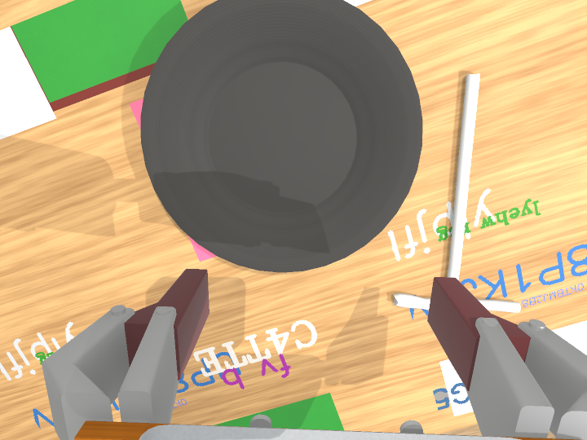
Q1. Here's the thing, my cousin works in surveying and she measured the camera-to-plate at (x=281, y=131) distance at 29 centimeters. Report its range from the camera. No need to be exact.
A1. Relative to the camera, the plate at (x=281, y=131) sits at a depth of 29 centimeters.

